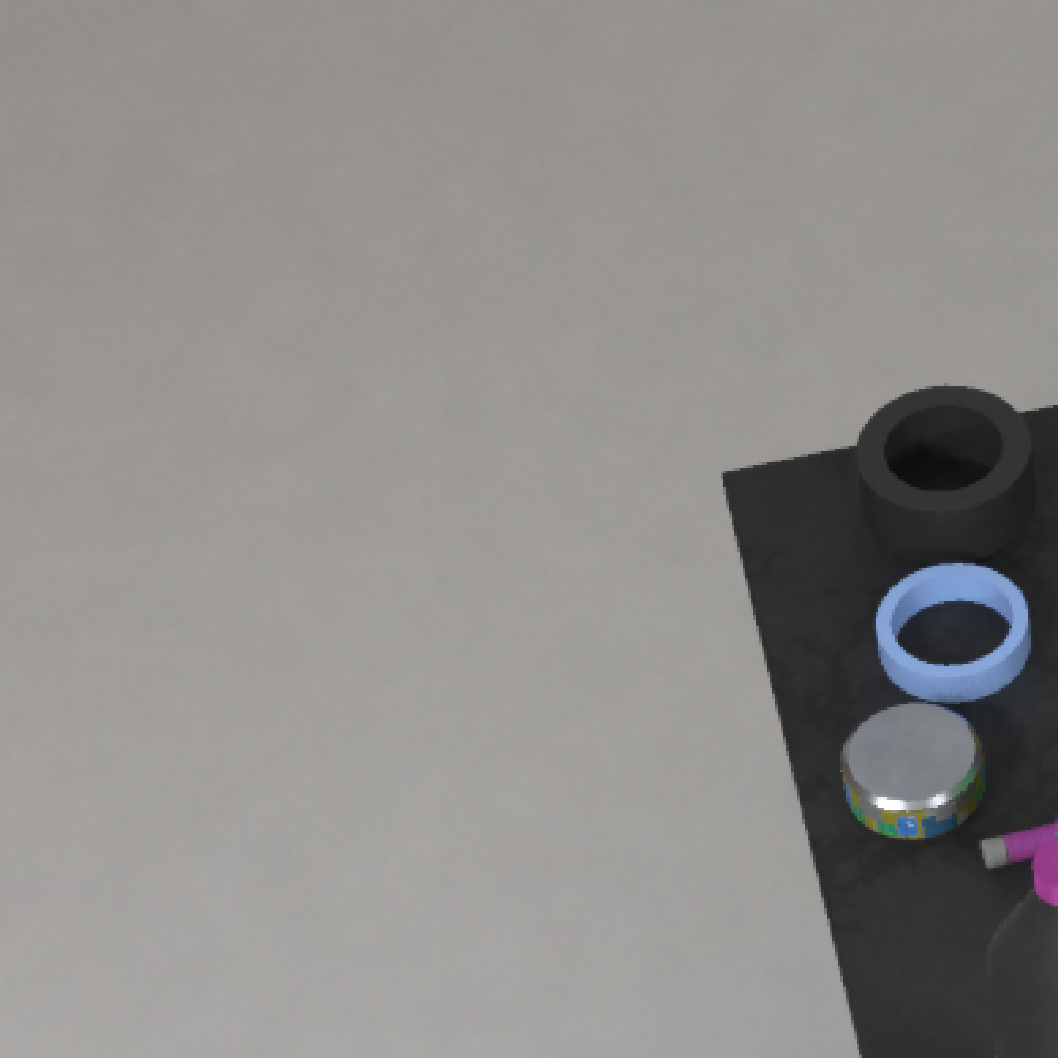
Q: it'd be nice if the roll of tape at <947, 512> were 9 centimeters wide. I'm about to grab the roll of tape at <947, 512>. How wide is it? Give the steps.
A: Depth: about 269.7 cm
Edge pixels: (860, 474), (1032, 474)
Span in the image = 1032 - 860 = 172 px
Focal length: about 4270 px
Actual span = depth * span in the image / focal length = 269.7 * 172 / 4270 = 10.9 cm
